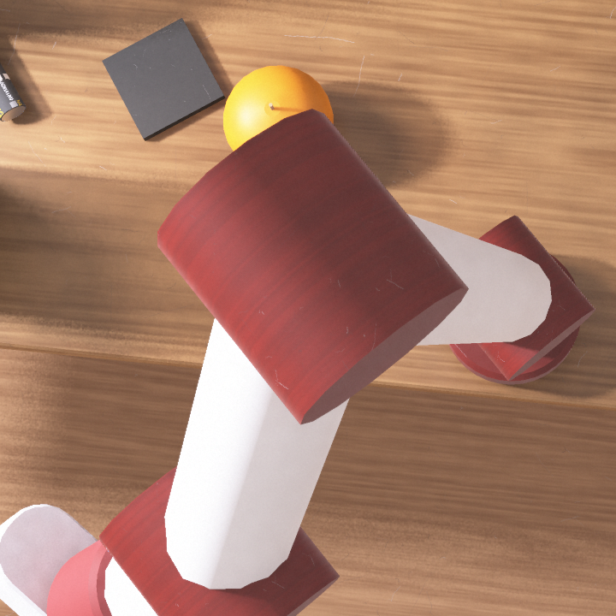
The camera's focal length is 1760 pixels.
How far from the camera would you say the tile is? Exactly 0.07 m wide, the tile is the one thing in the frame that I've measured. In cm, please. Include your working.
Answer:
True size ≈ 7.0 cm (given)
Endpoints: (123, 100), (203, 58)
Apparent size = √((203 − 123)² + (100 − 58)²) = 90 px
Depth = focal length × true size ÷ apparent size = 1760 × 7.0 ÷ 90 = 136.9 cm
